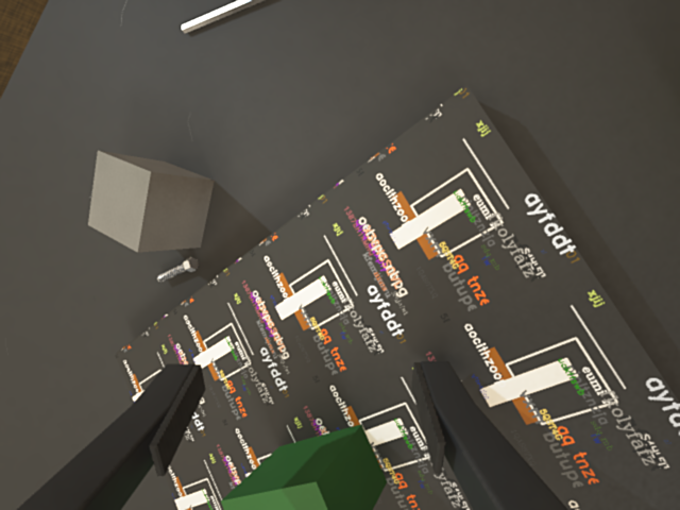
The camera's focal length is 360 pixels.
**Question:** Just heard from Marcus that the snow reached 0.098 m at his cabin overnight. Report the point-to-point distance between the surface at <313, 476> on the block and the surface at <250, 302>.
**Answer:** Roughly 0.07 m

